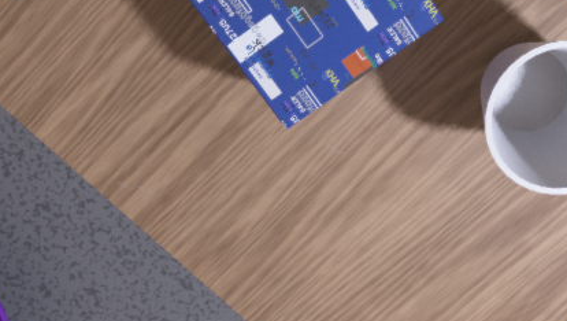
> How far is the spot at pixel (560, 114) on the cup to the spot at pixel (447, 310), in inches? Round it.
I get 6 inches.
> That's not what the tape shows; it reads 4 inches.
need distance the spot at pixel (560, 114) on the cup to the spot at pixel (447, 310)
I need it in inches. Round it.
According to the information above, 4 inches.
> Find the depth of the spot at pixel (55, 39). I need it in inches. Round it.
The camera is 13 inches from the spot at pixel (55, 39).
